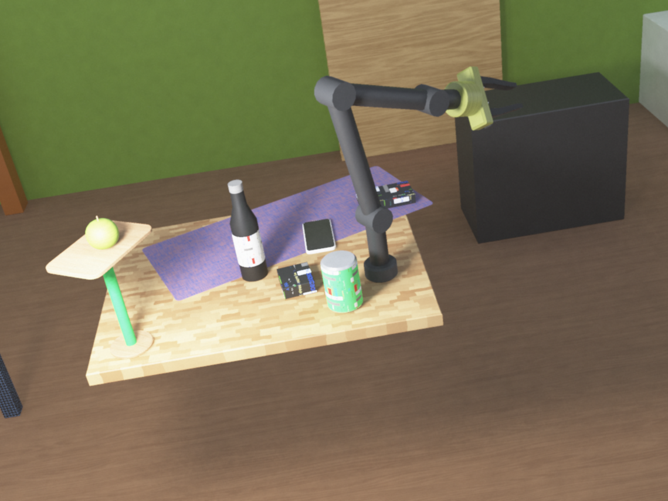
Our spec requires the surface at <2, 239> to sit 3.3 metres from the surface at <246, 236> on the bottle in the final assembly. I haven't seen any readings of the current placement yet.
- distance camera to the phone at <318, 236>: 2.01 metres
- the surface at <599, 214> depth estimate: 3.64 metres
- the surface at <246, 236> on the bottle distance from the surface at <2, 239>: 2.89 metres
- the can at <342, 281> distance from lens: 1.7 metres
